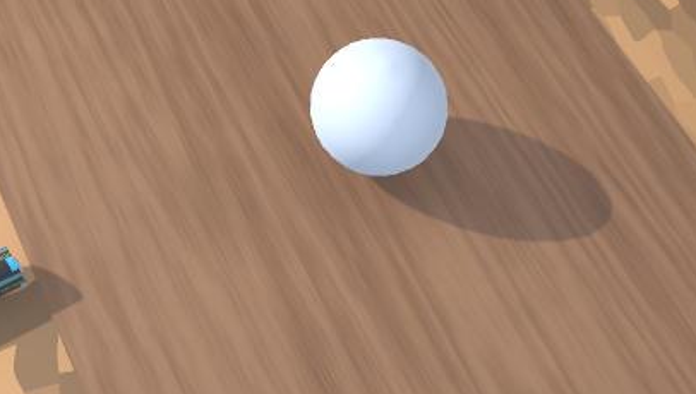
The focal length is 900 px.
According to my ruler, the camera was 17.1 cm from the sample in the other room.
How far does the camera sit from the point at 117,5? 50.3 cm.
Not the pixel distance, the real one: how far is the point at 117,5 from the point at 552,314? 28.2 cm.
